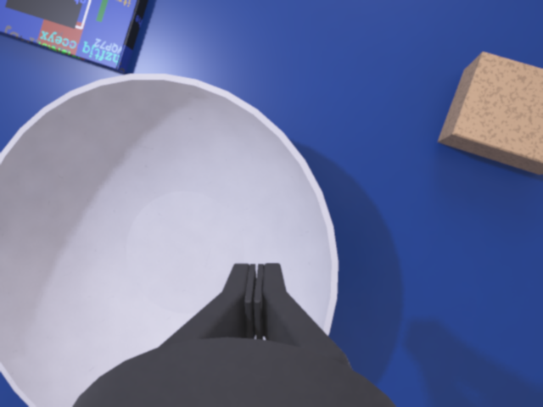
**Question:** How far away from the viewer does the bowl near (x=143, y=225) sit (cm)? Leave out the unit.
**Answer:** 28.8

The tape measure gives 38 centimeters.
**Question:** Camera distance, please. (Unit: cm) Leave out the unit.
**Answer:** 38

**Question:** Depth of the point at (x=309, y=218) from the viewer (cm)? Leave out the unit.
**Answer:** 31.6

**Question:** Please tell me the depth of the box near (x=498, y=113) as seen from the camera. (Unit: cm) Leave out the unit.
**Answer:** 29.9

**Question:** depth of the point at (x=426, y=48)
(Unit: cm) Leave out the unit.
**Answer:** 35

